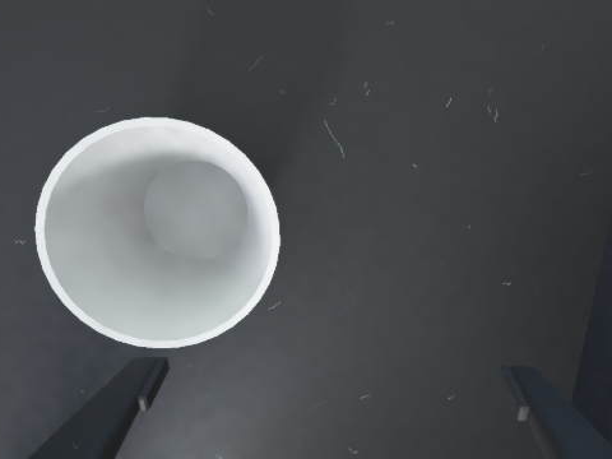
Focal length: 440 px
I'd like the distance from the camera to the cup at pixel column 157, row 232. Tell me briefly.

Maybe 25.5 cm.

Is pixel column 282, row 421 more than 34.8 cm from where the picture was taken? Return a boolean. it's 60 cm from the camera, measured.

True

